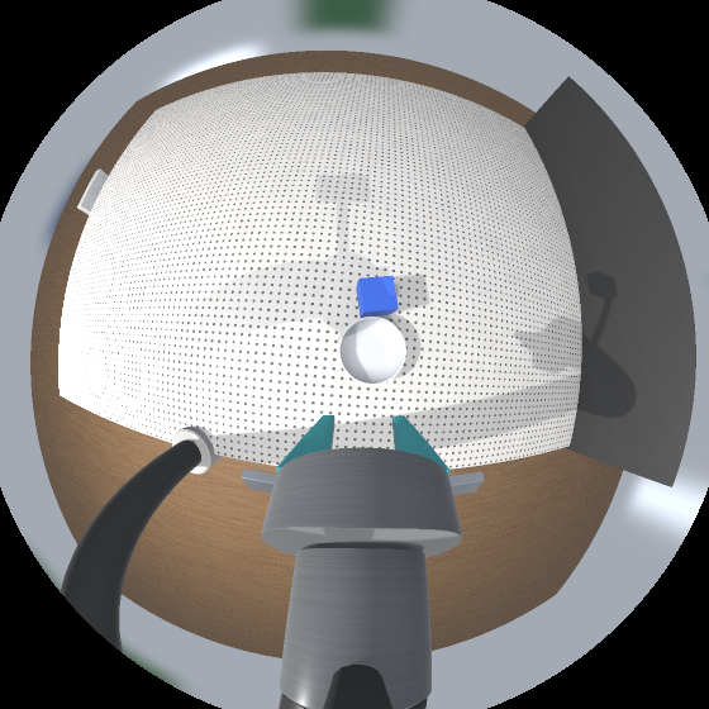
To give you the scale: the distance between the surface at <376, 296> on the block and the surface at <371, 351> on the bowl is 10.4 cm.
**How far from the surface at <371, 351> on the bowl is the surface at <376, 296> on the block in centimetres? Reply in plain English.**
10.4 centimeters

